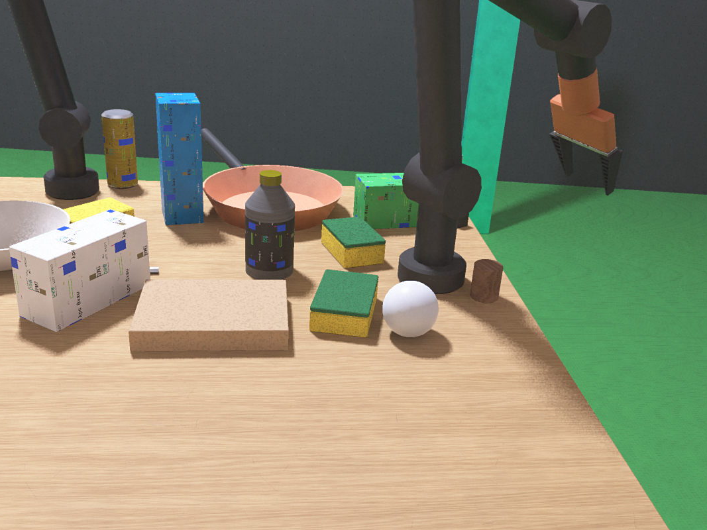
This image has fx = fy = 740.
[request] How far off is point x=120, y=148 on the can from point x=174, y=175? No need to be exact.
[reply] Approx. 20 cm
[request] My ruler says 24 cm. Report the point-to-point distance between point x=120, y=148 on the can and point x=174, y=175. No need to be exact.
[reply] 24 cm
